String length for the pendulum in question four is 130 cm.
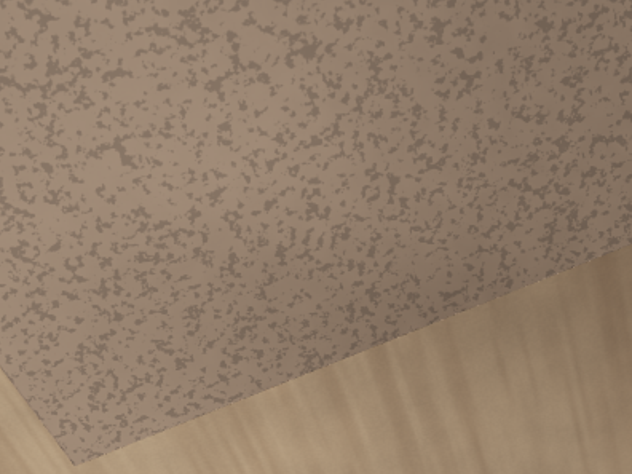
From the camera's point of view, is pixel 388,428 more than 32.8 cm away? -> No
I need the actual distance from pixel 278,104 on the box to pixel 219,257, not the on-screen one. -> Roughly 3.5 cm.
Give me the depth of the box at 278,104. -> Depth: 17.9 cm.
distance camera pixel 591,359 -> Depth: 25.7 cm.
